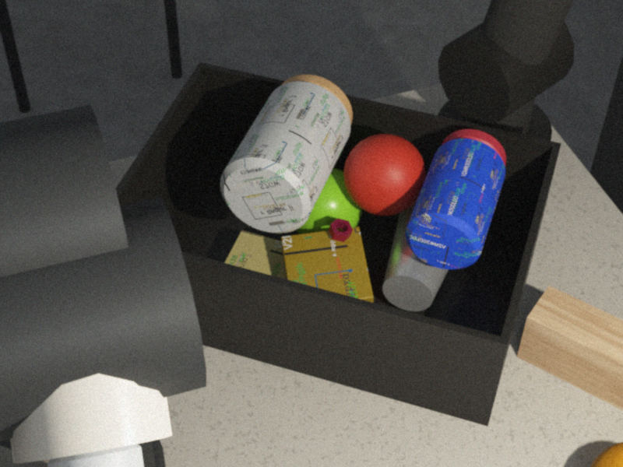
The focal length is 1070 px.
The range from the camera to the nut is 103.2 cm.
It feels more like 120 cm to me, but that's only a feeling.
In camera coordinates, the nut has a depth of 103.2 cm.
